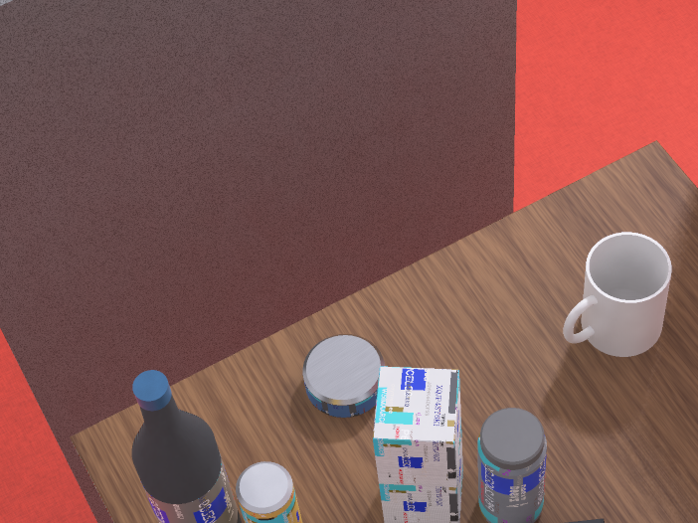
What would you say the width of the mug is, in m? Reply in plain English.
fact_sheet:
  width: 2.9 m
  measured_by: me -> About 0.09 m, going by the photo. Is 2.9 m a typo?
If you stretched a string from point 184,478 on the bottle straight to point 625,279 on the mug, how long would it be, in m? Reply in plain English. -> My estimate is 0.55 m.
